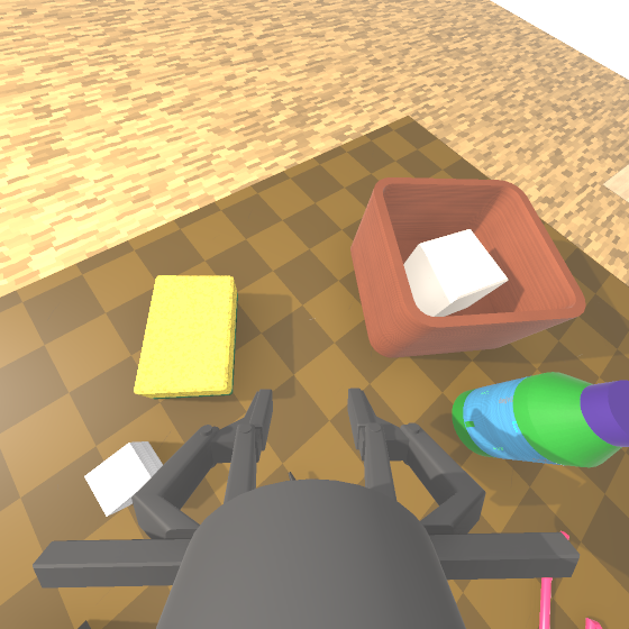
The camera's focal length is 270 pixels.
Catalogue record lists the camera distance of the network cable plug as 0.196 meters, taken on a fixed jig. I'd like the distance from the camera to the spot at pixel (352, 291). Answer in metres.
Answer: 0.258 meters
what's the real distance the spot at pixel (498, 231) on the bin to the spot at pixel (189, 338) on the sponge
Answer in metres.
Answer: 0.287 meters
